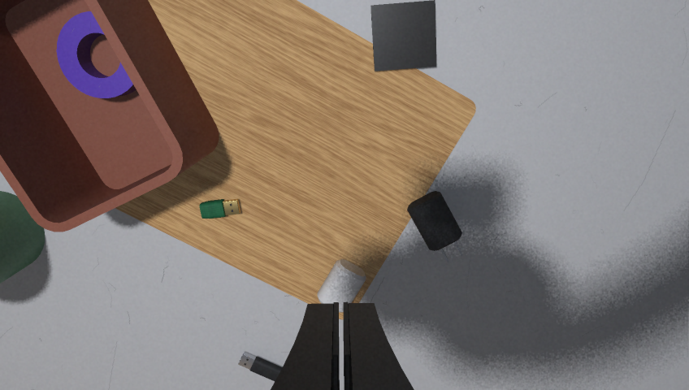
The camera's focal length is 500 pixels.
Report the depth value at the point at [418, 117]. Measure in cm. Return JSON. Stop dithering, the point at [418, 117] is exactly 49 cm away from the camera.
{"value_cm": 49}

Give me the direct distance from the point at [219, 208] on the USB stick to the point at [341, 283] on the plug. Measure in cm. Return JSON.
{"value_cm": 15}

